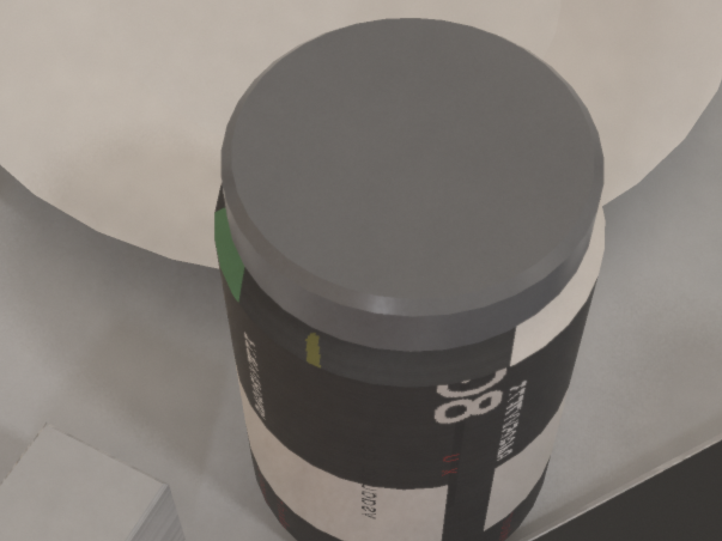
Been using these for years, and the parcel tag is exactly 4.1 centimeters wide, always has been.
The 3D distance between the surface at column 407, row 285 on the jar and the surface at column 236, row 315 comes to 4.2 centimeters.
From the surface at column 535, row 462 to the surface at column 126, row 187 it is 13.9 centimeters.
